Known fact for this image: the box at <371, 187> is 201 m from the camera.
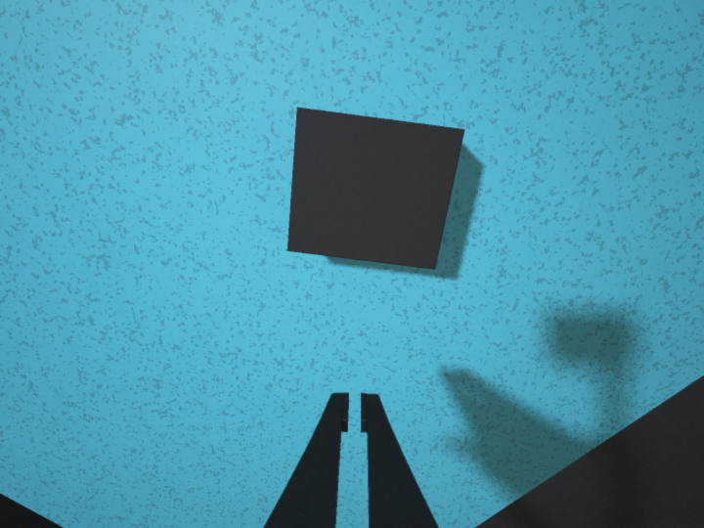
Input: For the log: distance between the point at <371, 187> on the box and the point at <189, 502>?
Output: 335 mm.
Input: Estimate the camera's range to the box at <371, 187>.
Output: I think there's been a mix-up: it looks like 201 mm, not 201 m.
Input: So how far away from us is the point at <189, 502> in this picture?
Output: 344 mm.
